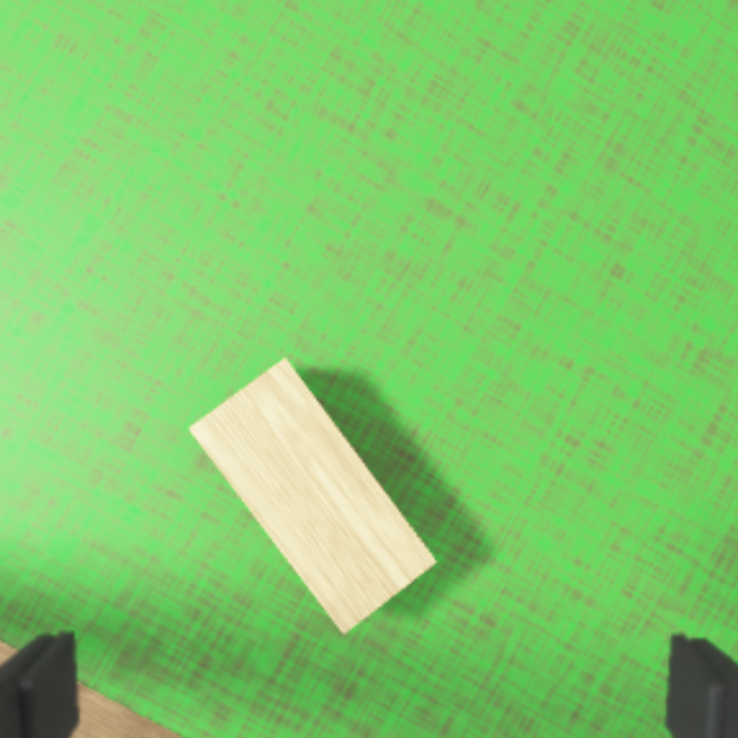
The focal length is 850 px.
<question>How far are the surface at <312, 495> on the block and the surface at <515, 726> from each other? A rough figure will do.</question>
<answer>0.21 m</answer>
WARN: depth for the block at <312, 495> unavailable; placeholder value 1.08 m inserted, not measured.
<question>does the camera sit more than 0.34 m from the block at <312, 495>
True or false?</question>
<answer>true</answer>
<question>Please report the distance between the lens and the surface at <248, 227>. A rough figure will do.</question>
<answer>0.5 m</answer>
